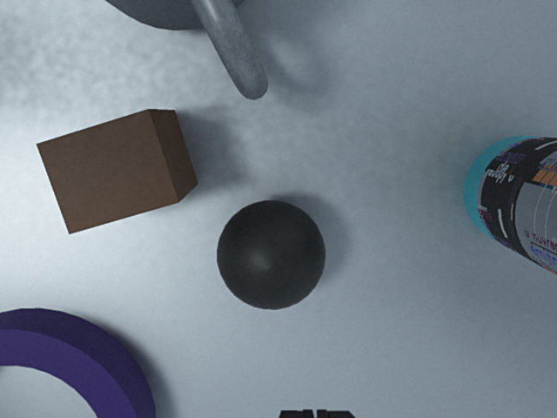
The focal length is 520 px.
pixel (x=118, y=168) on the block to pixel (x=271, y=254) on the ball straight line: 0.06m
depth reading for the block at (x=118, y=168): 0.172m
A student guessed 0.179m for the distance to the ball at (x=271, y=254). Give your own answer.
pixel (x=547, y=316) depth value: 0.234m
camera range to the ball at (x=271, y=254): 0.184m
